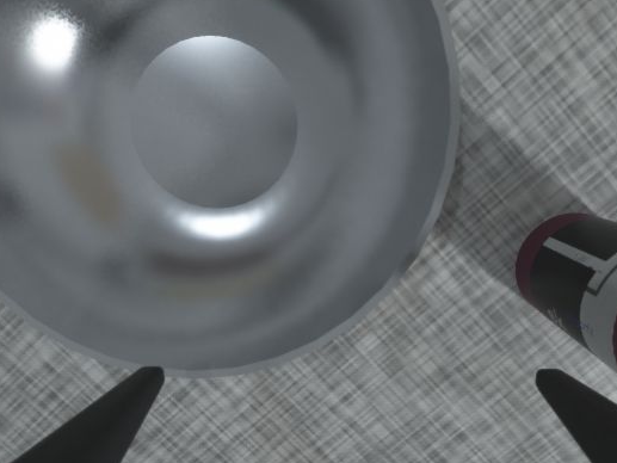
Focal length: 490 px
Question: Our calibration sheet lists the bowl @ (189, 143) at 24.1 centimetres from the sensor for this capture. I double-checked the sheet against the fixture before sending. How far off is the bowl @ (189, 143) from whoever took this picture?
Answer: 24.1 centimetres

